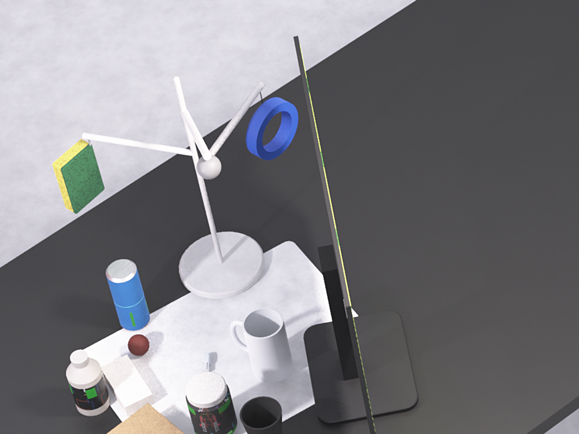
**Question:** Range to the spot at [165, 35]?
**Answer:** 20.6 ft.

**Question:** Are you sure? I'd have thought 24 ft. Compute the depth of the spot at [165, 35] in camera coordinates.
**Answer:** 20.6 ft.

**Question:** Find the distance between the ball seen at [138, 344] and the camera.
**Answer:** 14.5 ft.

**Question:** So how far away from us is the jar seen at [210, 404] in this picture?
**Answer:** 13.9 ft.

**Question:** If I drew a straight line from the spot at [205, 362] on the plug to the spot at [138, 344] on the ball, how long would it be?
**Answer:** 0.4 ft.

